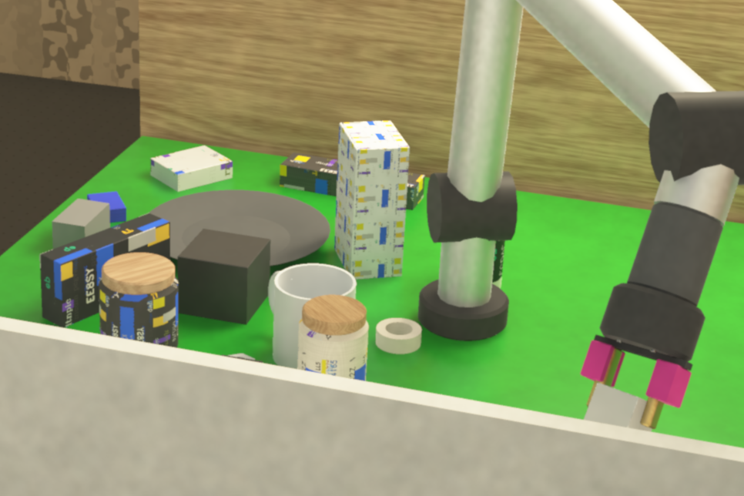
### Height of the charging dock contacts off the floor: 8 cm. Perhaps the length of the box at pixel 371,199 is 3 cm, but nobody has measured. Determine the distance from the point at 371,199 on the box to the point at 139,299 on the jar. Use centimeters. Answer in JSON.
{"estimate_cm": 35}

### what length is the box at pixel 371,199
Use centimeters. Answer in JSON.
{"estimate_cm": 20}

